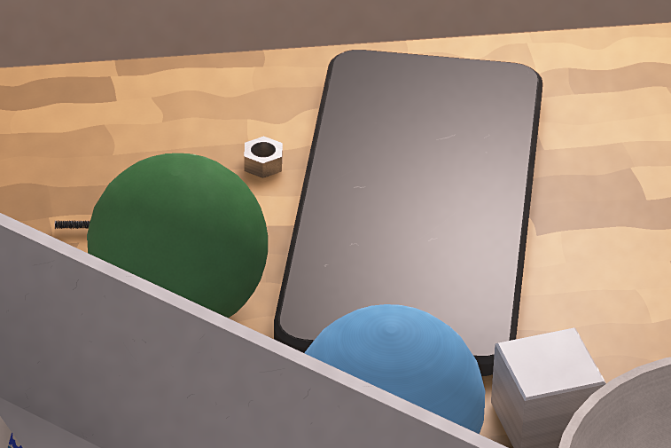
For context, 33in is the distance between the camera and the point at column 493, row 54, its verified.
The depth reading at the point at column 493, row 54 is 33in.
